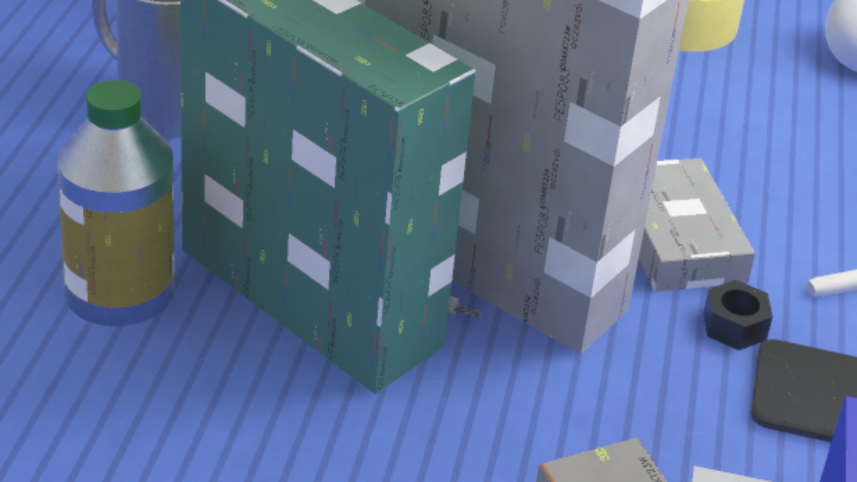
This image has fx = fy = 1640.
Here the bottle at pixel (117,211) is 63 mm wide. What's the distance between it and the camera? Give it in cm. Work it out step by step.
Actual span = 6.3 cm (from the question)
Endpoints: (60, 203), (173, 202)
Span in the image = sqrt((173 - 60)^2 + (203 - 202)^2) = 113 px
Depth = focal length * actual span / span in the image = 1640 * 6.3 / 113 = 91.4 cm
